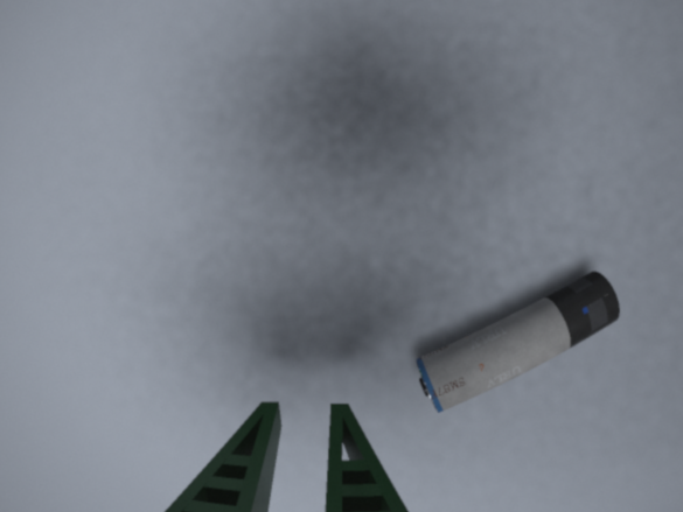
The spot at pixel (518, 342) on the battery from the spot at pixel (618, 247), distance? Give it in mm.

53 mm.

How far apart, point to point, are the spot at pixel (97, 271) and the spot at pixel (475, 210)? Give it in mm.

118 mm.

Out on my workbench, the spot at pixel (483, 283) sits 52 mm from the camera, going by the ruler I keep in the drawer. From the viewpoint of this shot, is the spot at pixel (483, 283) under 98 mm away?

Yes.

